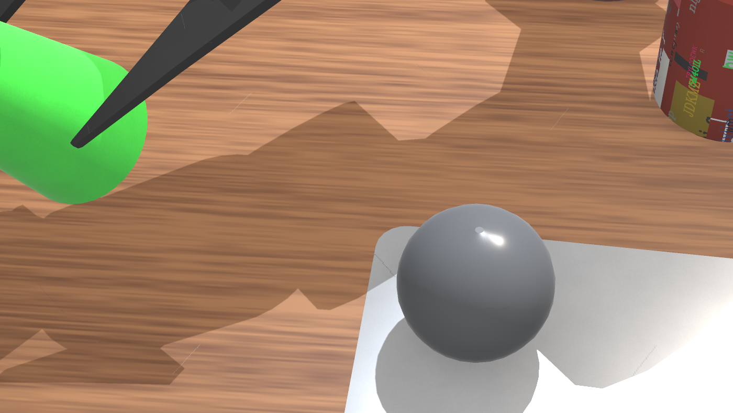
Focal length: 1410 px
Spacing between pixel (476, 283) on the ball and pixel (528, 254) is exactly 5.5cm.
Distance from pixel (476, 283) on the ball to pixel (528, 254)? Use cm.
5.5cm.
